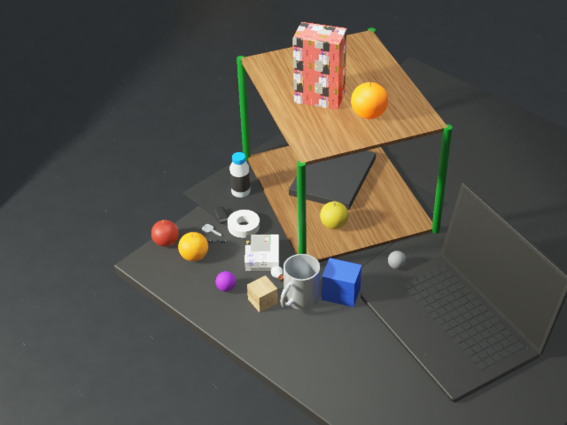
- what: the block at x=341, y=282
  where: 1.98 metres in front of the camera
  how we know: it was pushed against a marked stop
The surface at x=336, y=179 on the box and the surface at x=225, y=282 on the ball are 0.41 metres apart.
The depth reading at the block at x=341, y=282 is 1.98 metres.
